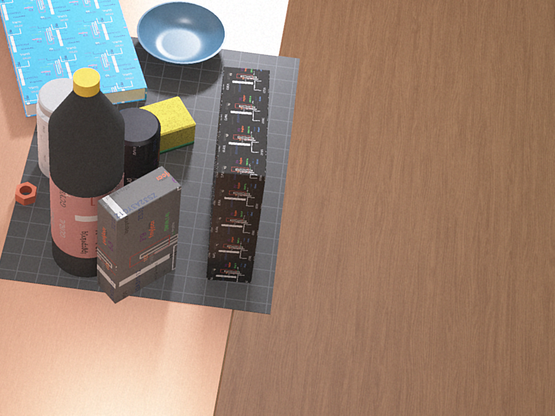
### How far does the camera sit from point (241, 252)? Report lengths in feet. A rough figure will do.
The camera is 6 feet from point (241, 252).

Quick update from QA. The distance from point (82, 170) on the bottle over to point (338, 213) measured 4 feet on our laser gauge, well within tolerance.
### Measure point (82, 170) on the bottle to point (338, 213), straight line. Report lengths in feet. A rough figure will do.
Based on your figure, 4 feet.

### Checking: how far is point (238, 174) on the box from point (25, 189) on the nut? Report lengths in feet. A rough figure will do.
It comes to 1 foot.

